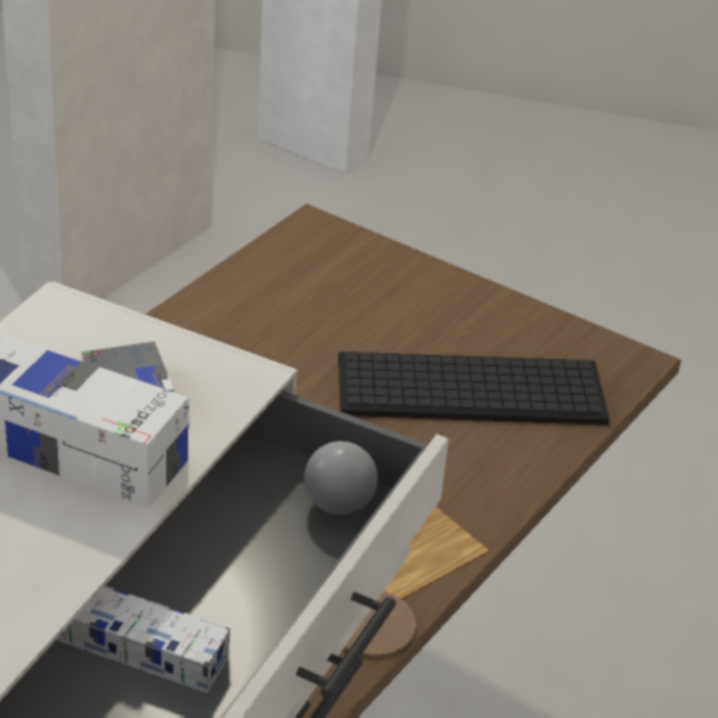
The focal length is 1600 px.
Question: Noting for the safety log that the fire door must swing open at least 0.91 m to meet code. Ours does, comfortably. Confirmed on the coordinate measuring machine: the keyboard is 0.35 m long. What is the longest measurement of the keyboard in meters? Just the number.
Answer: 0.35

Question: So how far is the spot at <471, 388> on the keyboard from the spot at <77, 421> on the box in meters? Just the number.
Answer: 0.94

